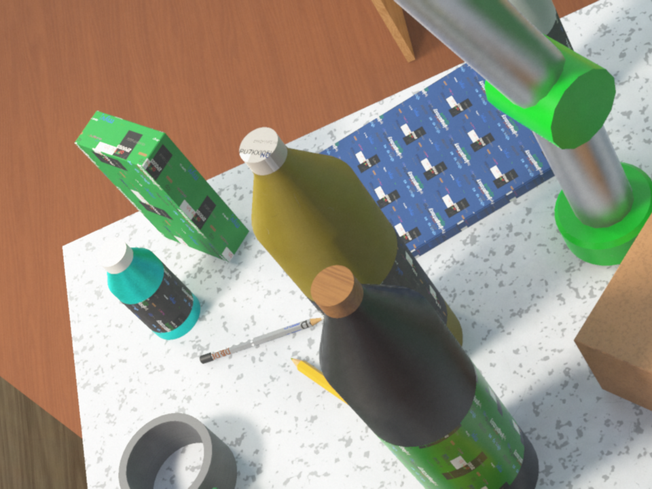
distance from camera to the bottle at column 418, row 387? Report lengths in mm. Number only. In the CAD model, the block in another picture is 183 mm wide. 949
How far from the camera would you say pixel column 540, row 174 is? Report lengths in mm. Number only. 1264
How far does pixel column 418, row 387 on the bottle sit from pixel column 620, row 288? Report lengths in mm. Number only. 220
